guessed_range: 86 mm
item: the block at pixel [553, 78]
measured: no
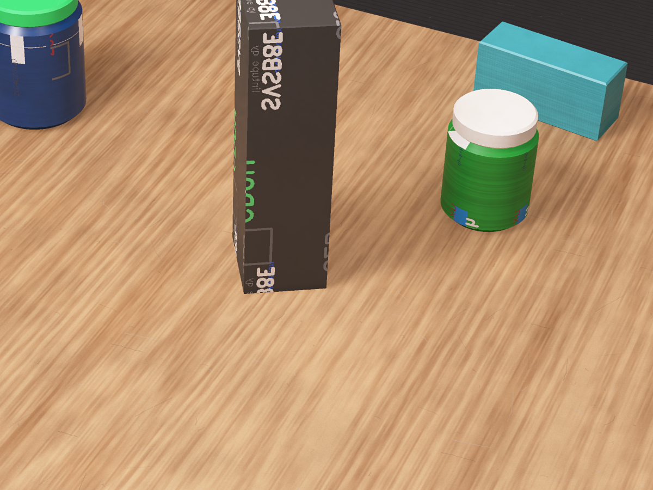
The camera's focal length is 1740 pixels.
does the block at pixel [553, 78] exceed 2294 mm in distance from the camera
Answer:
no
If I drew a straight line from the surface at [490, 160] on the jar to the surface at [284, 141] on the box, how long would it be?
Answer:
Approximately 185 mm.
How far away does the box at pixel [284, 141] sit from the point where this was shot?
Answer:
Around 1207 mm.
